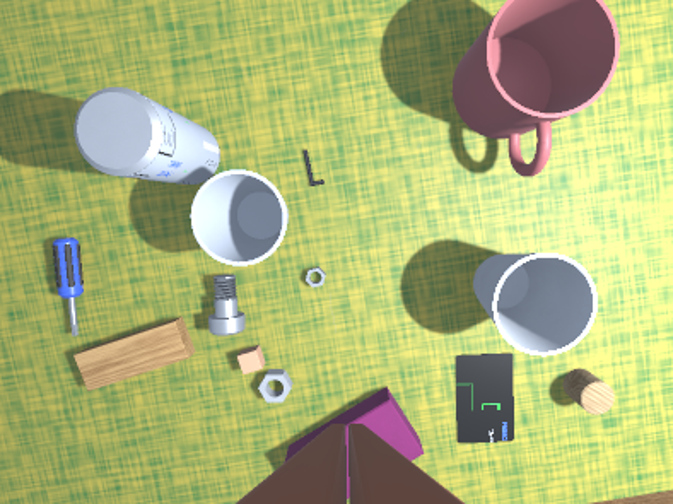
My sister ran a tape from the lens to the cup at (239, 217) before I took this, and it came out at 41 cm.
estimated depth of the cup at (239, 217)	41 cm
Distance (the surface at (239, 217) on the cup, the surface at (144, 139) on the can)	14 cm
